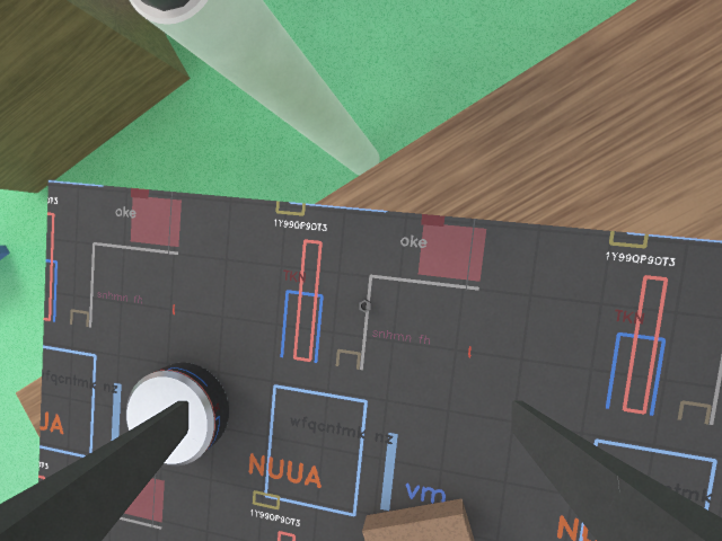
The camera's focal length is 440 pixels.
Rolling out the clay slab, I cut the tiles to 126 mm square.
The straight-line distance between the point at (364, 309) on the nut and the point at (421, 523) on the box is 179 mm.
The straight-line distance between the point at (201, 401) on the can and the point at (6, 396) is 1669 mm.
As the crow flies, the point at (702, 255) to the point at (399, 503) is 310 mm.
